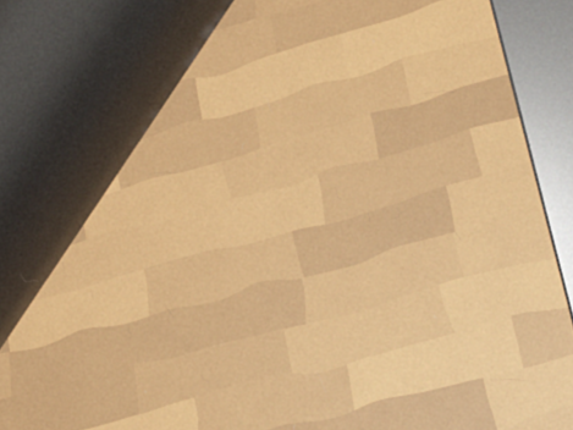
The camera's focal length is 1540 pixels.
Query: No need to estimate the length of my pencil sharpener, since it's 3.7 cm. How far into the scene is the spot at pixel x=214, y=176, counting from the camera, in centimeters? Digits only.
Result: 167.7
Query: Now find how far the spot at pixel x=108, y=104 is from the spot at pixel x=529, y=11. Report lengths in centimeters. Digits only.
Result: 59.8
